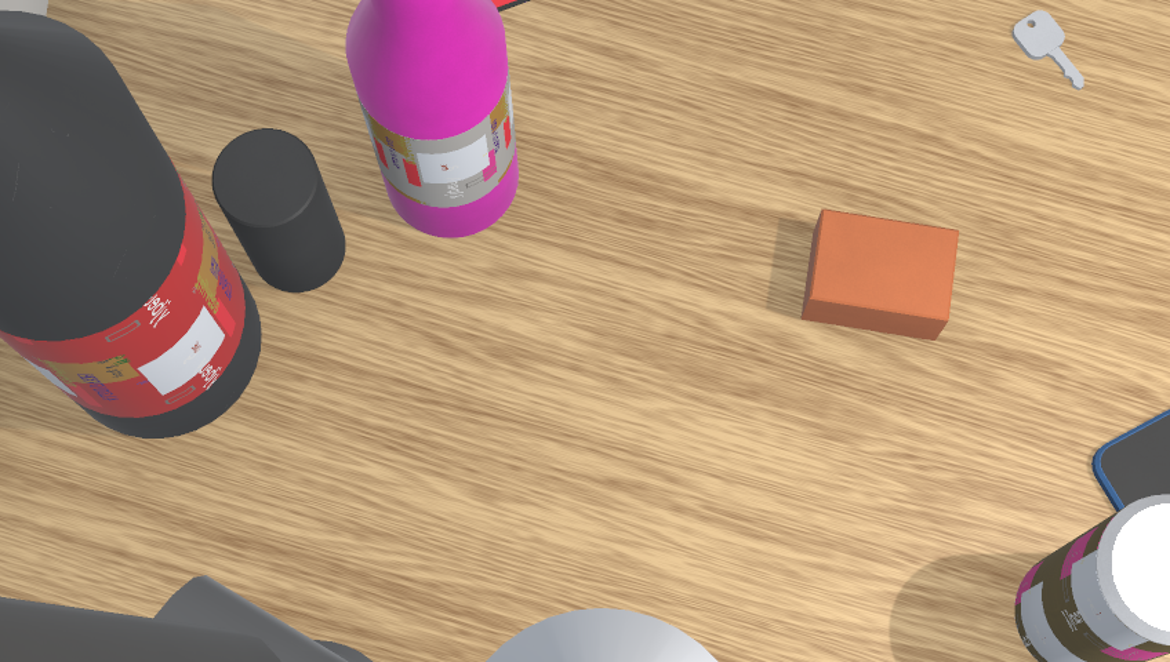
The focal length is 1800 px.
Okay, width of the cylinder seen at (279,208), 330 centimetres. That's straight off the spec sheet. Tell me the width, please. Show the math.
330 centimetres can't be right, so I'll go by the picture.
Distance: about 71.9 cm
Edge pixels: (234, 233), (326, 188)
Size in pixels = sqrt((326 - 234)^2 + (233 - 188)^2) = 102 px
Actual size = distance * size in pixels / focal length = 71.9 * 102 / 1800 = 4.1 cm
